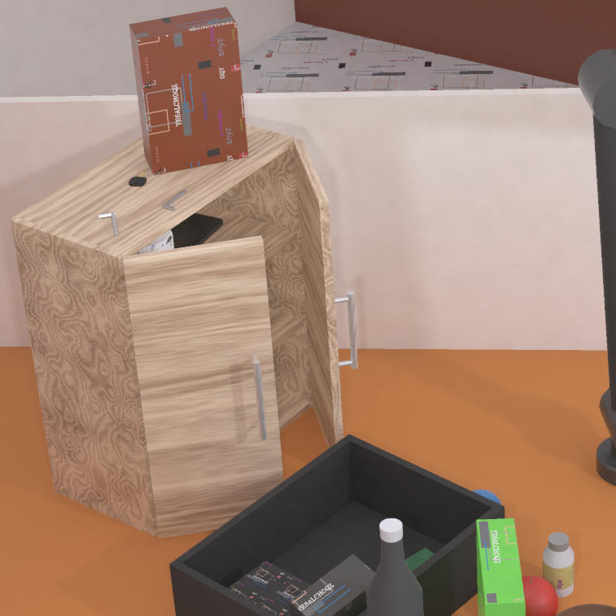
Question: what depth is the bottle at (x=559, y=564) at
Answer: It's roughly 2.89 m from the lens.

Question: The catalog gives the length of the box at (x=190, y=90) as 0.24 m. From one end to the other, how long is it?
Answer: It's 0.24 m, as stated.

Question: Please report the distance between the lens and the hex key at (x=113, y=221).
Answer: 2.98 m from the camera.

